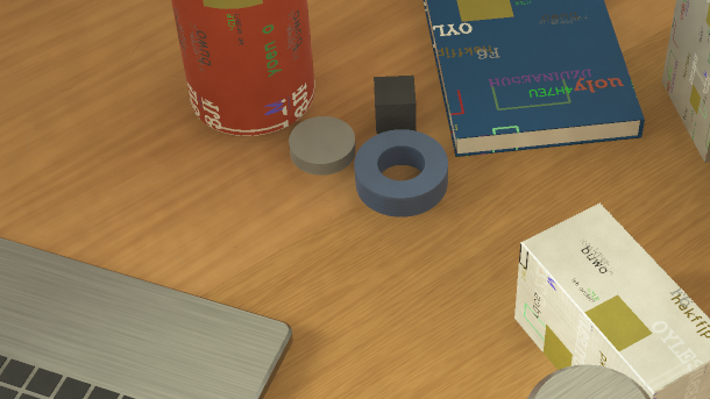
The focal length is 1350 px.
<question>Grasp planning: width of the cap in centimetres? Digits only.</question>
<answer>4.5</answer>
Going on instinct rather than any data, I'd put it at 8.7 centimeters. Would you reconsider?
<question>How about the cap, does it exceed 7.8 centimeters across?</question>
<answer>nope</answer>
